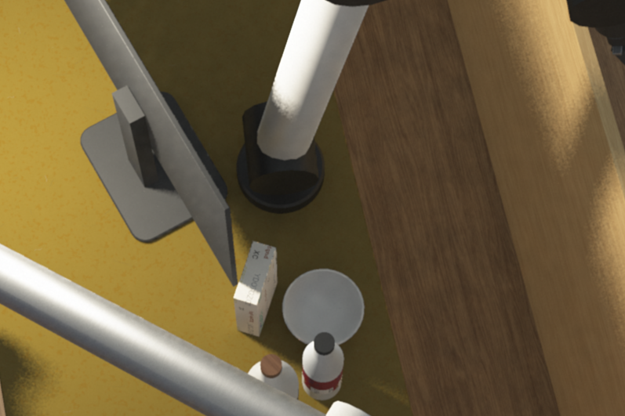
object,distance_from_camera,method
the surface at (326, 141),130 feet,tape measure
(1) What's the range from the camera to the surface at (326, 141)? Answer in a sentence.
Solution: 130 feet can't be right. It looks like about 9.2 feet.
